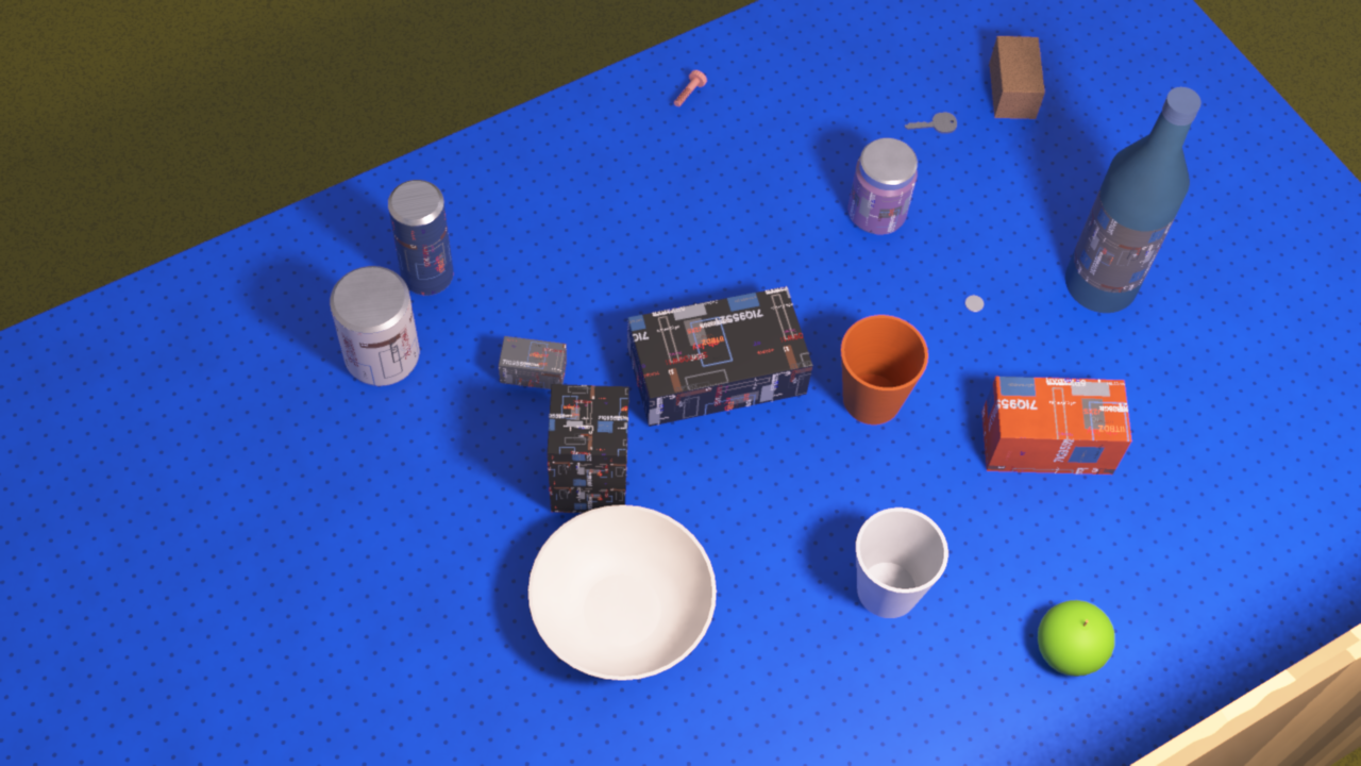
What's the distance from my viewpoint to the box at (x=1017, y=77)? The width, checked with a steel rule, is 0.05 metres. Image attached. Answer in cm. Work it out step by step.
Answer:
Real span: about 5.0 cm (as stated)
Edge pixels: (991, 80), (1042, 75)
Span in the image = sqrt((1042 - 991)^2 + (80 - 75)^2) = 51 px
Focal length: about 1780 px
Distance from the camera = focal length * real span / span in the image = 1780 * 5.0 / 51 = 174.5 cm
